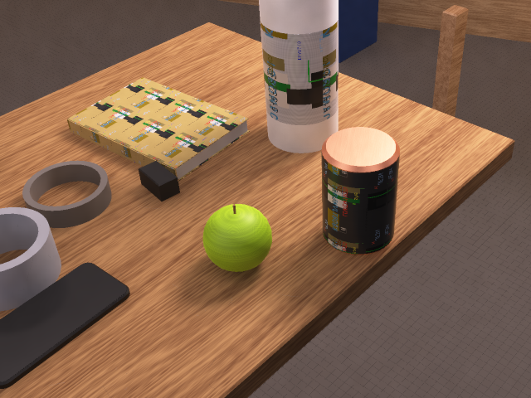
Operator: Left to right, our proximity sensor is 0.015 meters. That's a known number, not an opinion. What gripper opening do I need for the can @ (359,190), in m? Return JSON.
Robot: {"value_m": 0.071}
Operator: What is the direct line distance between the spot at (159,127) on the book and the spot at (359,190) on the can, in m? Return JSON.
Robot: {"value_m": 0.326}
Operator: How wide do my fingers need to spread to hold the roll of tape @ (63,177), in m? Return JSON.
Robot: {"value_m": 0.088}
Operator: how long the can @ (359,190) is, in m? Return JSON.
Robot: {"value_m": 0.126}
